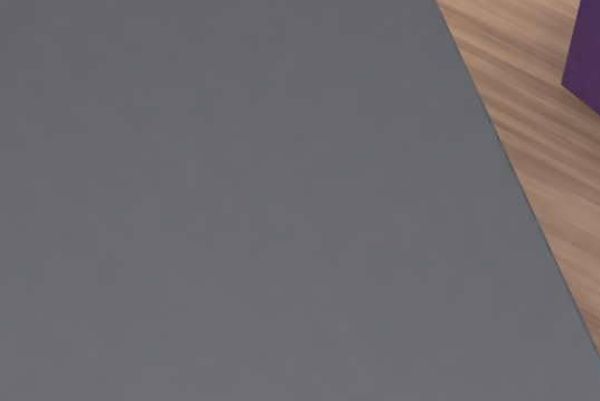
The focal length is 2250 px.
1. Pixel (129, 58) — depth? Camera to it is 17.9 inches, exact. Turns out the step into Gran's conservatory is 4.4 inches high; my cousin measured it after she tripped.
The answer is 17.9 inches.
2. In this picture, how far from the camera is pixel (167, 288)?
The camera is 16.8 inches from pixel (167, 288).
